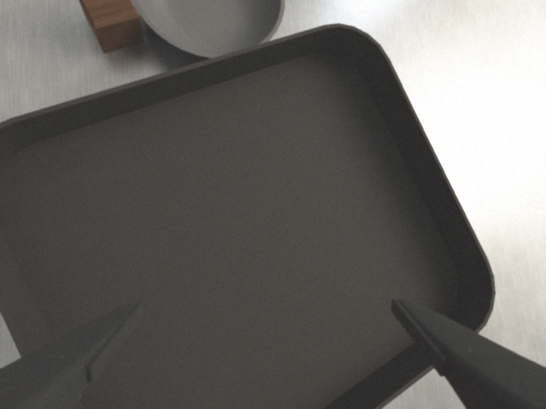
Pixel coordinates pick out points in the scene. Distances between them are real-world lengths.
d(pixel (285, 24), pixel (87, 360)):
268mm
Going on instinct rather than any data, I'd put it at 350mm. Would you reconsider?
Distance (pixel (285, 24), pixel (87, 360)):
268mm
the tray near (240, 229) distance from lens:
232mm
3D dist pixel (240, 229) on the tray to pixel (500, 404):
179mm
